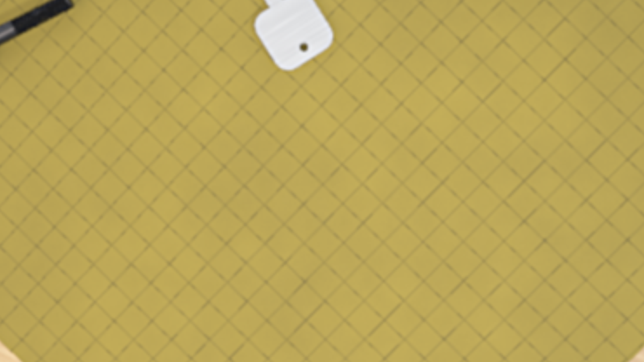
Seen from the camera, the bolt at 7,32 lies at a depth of 29.4 cm.
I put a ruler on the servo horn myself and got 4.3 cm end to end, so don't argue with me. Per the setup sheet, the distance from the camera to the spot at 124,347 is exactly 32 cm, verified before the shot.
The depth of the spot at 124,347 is 32 cm.
